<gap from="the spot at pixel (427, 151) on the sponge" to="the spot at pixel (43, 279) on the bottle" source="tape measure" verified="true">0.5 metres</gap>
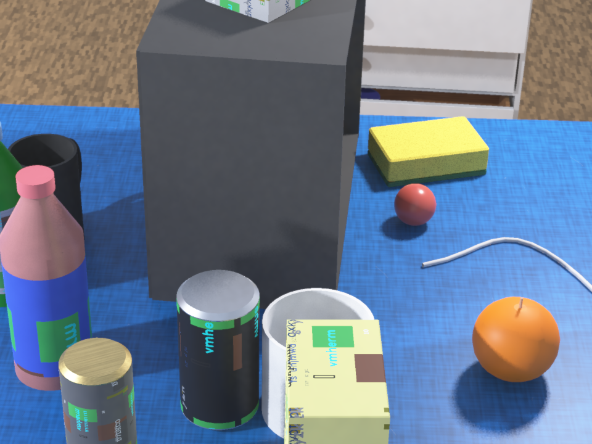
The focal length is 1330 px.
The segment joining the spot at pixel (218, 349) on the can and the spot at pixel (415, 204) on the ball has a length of 0.36 metres.
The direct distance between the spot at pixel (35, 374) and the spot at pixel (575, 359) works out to 0.47 metres.
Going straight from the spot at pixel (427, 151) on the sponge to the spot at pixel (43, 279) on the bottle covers 0.5 metres.
